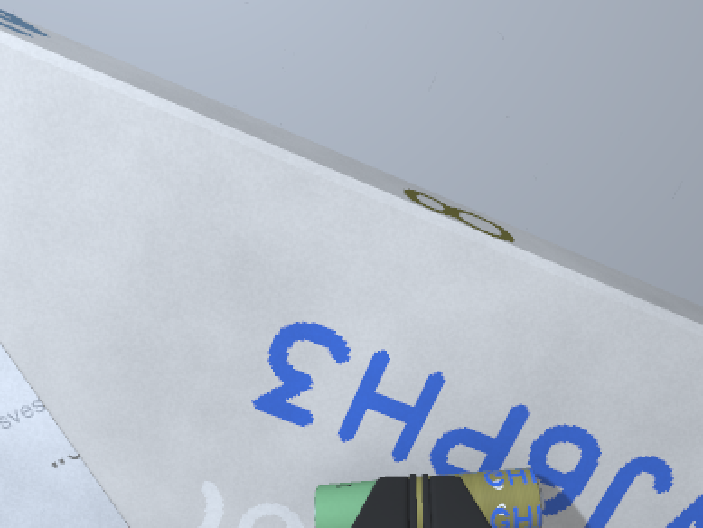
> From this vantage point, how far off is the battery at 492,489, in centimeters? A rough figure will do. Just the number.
16
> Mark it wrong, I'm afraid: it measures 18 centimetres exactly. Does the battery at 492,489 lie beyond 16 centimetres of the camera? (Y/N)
Y
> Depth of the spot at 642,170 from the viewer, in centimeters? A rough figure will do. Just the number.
90
